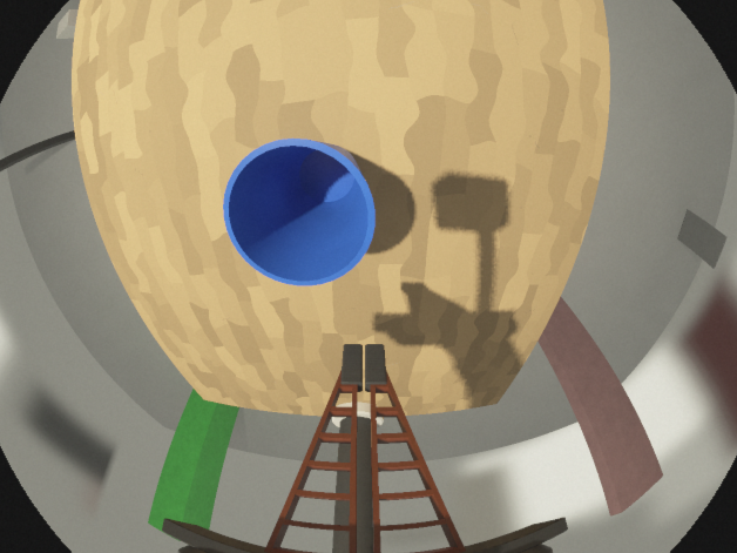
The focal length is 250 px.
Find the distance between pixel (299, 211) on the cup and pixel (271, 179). That's roughly 1.5 inches.
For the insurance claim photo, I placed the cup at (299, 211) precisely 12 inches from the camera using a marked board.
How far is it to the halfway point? That comes to 6 inches.
